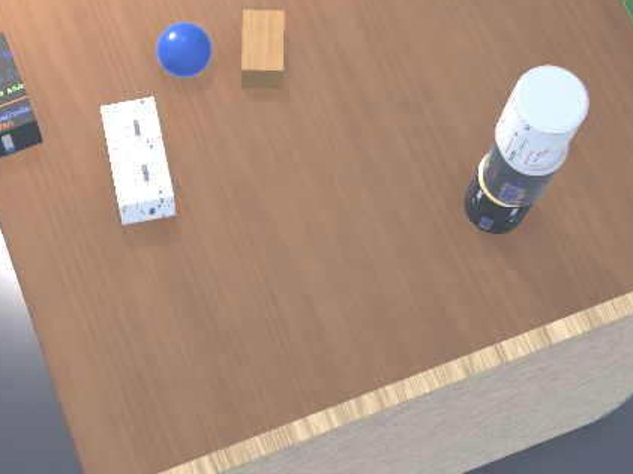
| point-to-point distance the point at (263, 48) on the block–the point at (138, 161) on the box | 0.22 metres |
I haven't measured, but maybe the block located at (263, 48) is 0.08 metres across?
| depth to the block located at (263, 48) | 1.75 metres |
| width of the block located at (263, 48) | 0.05 metres |
